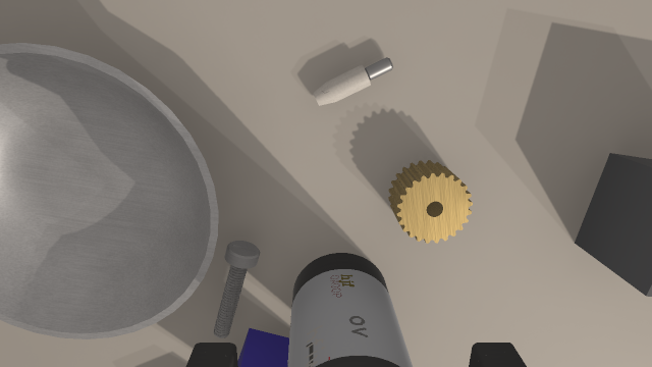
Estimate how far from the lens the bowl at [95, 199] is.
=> 0.174 m
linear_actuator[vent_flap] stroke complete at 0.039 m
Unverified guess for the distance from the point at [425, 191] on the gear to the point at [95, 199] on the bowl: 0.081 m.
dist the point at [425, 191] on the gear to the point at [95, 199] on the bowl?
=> 0.143 m
